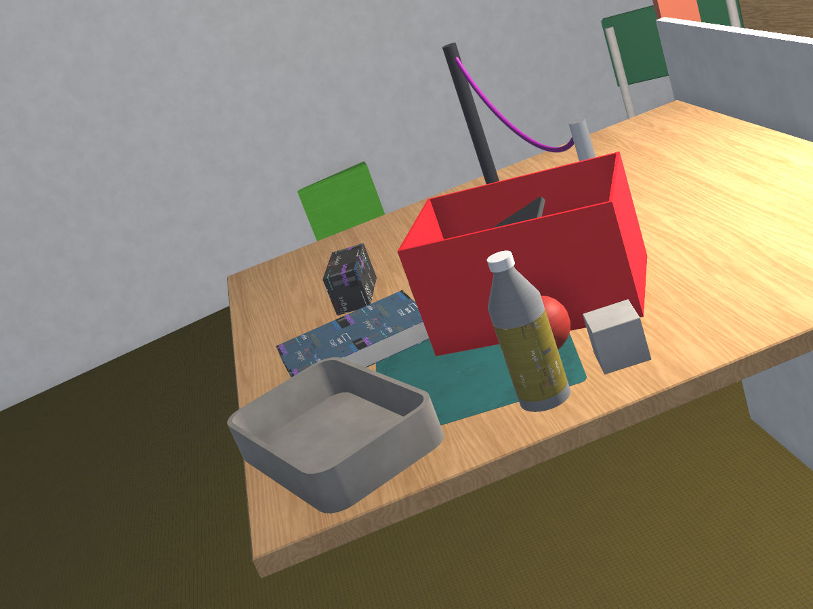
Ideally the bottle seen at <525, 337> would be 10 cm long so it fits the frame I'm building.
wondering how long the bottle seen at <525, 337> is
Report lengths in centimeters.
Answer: Roughly 20.3 cm.
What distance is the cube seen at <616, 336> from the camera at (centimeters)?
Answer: Roughly 123.8 cm.
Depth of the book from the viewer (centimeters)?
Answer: Roughly 154.2 cm.
